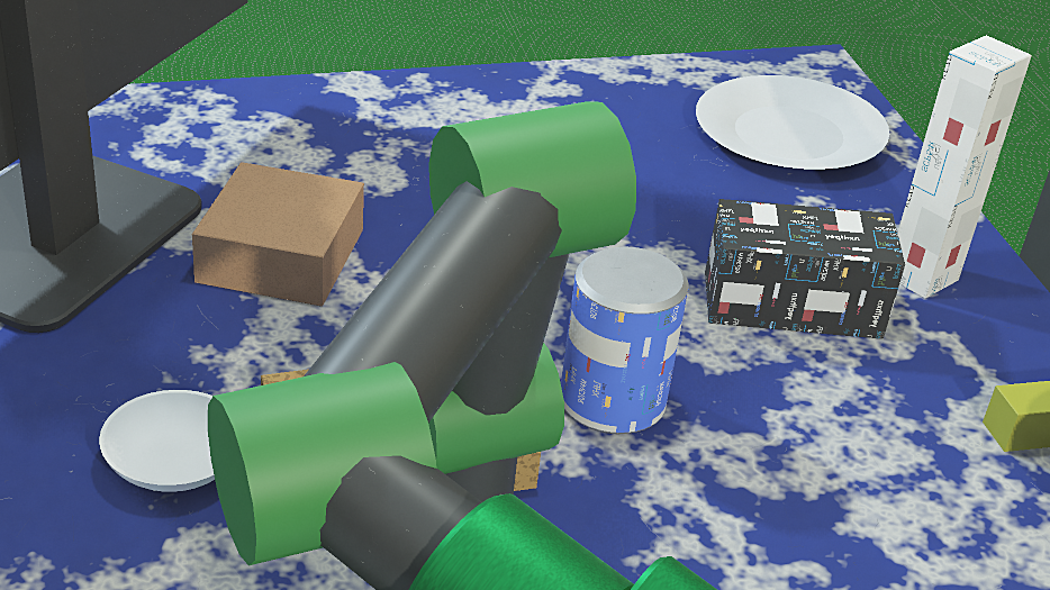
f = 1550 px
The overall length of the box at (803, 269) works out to 137 millimetres.
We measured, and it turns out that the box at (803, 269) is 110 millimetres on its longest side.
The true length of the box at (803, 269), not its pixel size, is 110 millimetres.
